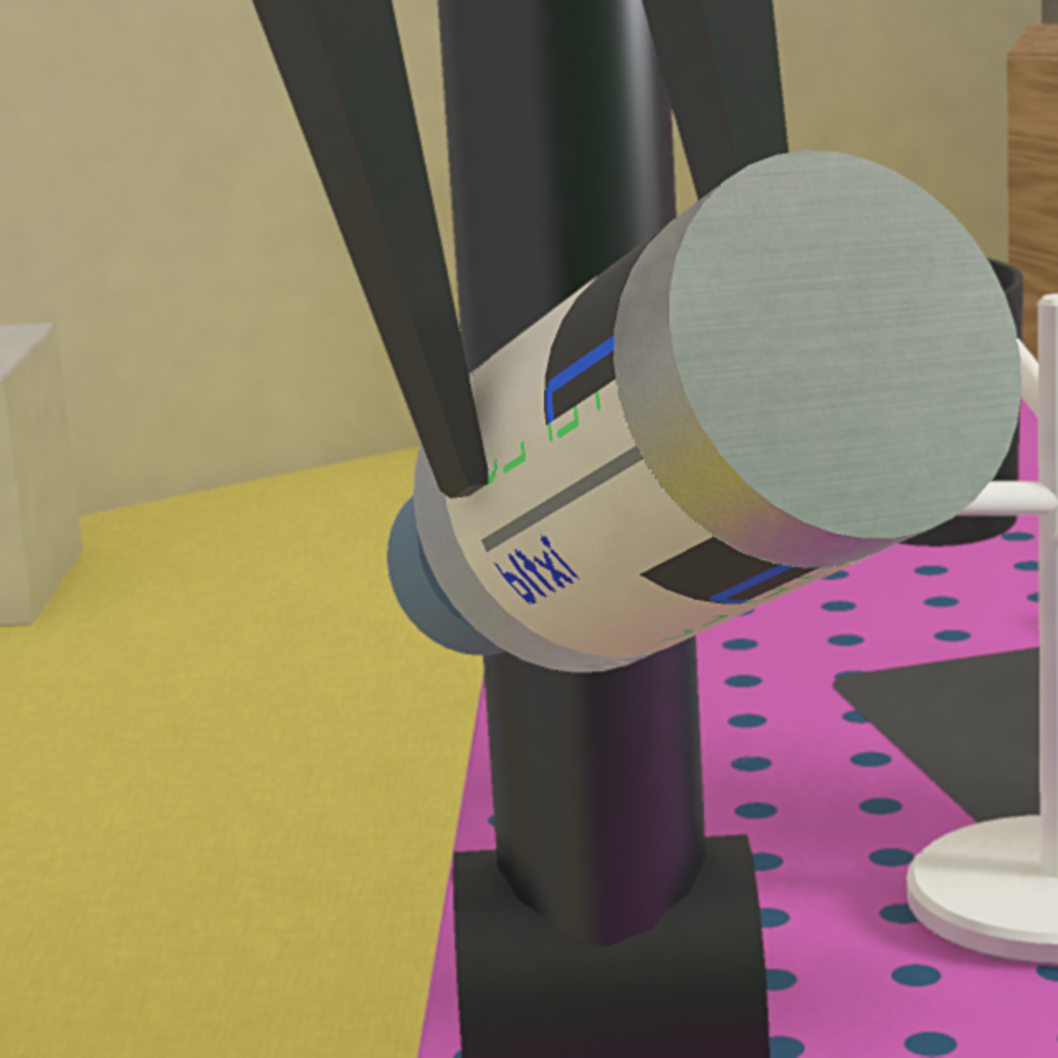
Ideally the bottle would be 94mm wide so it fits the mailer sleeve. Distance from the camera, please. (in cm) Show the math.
Real span ≈ 4.8 cm
Edge pixels: (616, 263), (771, 599)
Apparent span = √((771 - 616)² + (599 - 263)²) = 370 px
Focal length ≈ 2660 px
Distance = focal length × real span / apparent span = 2660 × 4.8 / 370 = 34.5 cm
